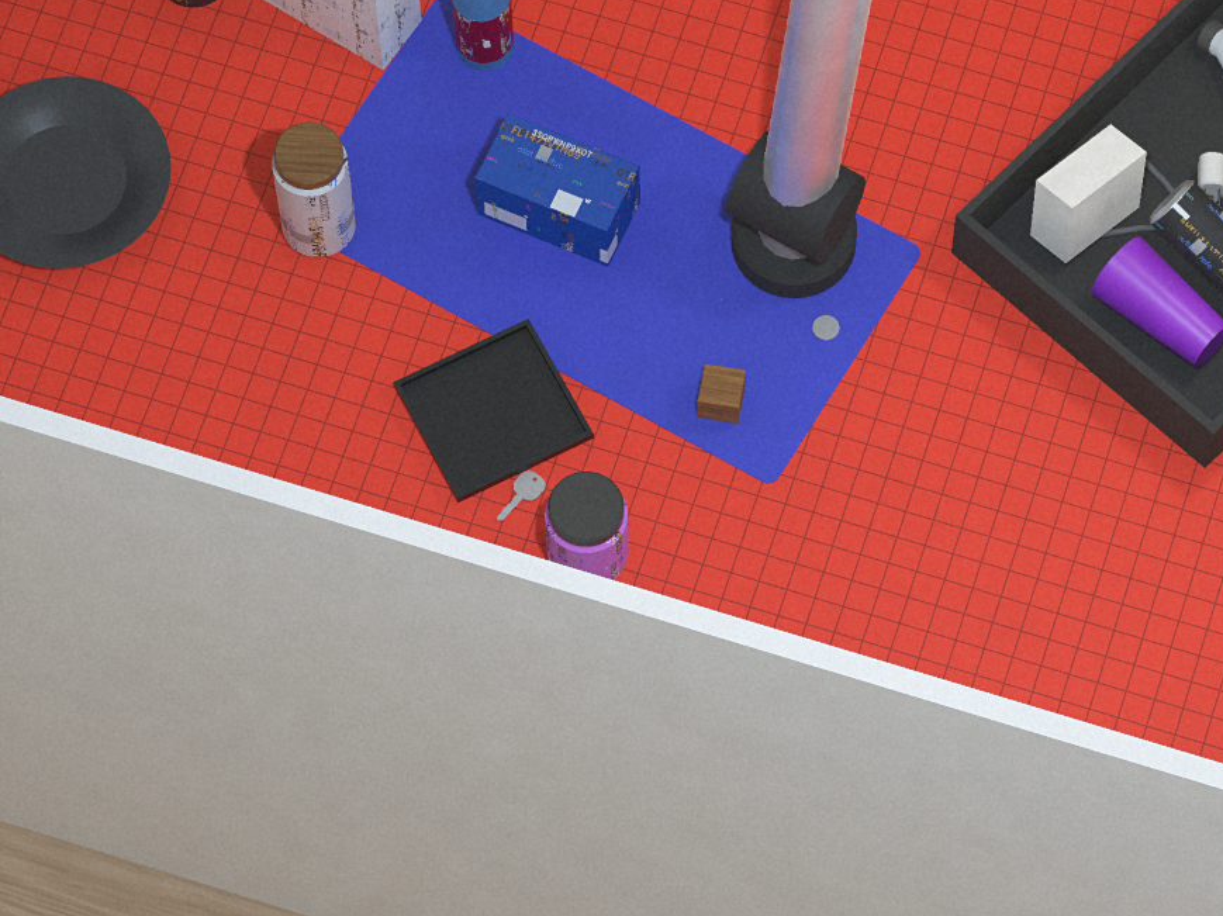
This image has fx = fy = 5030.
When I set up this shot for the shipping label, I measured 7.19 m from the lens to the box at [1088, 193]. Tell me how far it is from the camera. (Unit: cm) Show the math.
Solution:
Depth = 719.0 cm (as stated)
There's nothing to calculate: the depth is 719.0 cm.
